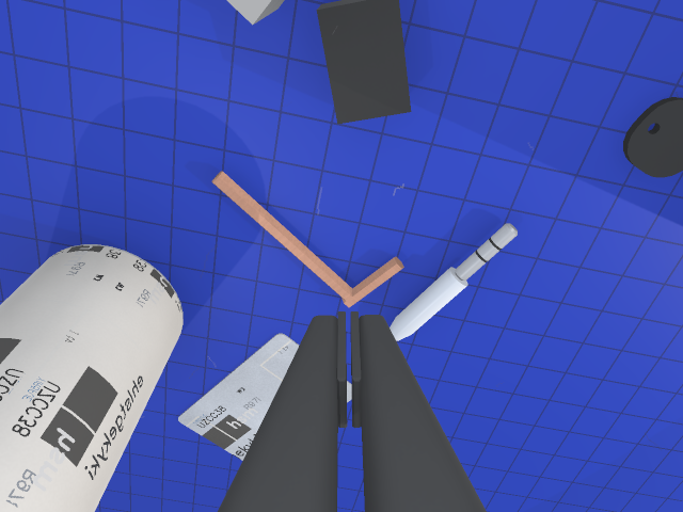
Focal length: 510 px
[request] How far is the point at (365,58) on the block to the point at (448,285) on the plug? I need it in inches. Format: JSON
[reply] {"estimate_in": 3.9}
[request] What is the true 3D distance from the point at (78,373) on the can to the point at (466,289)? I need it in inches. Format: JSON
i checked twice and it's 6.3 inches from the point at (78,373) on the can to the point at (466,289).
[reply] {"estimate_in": 6.3}
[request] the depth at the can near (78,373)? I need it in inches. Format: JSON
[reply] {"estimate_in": 6.7}
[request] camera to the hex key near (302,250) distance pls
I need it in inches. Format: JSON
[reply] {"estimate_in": 8.6}
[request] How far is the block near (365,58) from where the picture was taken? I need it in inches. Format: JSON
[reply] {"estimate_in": 6.4}
